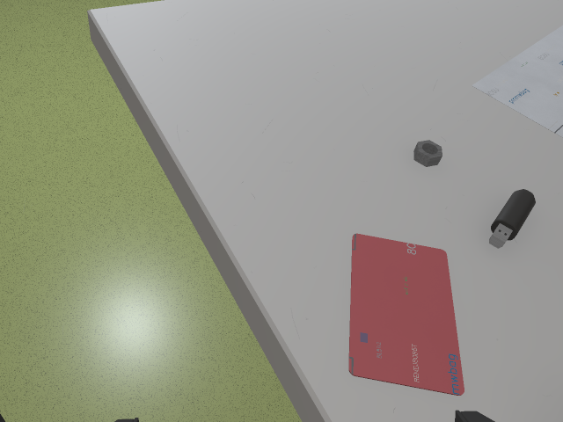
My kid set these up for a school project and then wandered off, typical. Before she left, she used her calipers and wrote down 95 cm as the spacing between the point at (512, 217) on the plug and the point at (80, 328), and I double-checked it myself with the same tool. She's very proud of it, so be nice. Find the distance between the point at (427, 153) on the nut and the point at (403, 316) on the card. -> It comes to 12.4 cm.
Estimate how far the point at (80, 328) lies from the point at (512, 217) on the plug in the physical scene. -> Using the given value, 95 cm.
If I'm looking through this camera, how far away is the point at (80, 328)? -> 105 cm.
